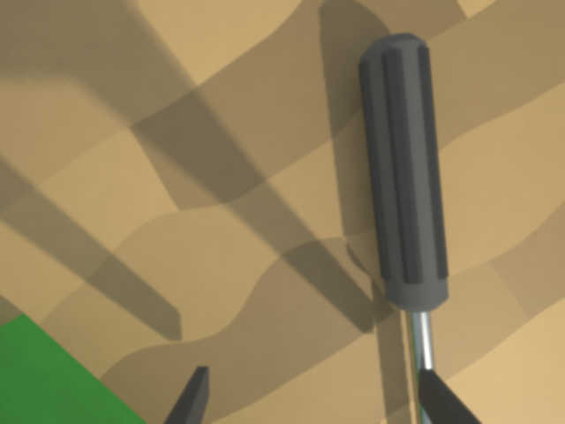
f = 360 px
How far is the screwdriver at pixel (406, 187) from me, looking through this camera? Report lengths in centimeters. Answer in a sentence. Along the camera's viewing axis, the screwdriver at pixel (406, 187) is 9.5 cm out.
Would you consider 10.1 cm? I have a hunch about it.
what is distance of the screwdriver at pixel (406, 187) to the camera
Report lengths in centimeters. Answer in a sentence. The camera depth at the screwdriver at pixel (406, 187) is 9.5 cm.
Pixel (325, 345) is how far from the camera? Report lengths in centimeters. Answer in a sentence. The camera sees pixel (325, 345) at a depth of 12 cm.
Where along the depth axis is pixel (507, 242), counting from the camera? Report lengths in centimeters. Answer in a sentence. Pixel (507, 242) has a depth from the camera of 11.8 cm.
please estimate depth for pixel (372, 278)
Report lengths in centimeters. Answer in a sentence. The distance between the lens and pixel (372, 278) is 11.8 cm.
